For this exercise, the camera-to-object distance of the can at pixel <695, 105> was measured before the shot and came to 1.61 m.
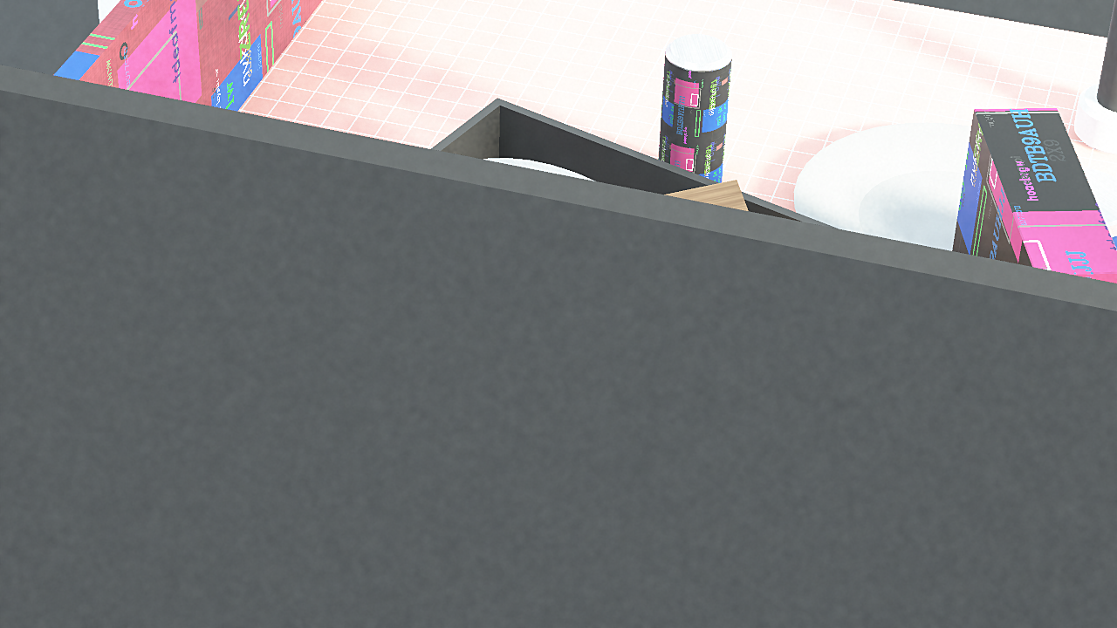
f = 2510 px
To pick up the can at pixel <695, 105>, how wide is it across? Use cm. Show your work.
Depth = 161.0 cm (given)
Edge pixels: (661, 104), (726, 109)
Size in the image = √((726 - 661)² + (109 - 104)²) = 65 px
True size = depth · size in the image / focal length = 161.0 · 65 / 2510 = 4.2 cm
